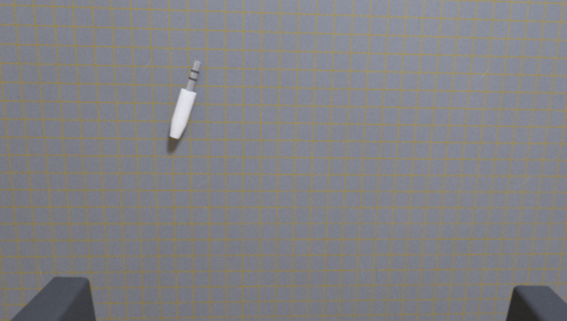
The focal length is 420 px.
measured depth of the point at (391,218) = 8in.
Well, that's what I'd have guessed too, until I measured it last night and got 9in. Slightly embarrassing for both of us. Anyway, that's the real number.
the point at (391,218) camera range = 9in.
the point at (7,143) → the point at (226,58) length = 5in.
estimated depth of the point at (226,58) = 8in.
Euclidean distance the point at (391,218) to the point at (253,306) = 4in.
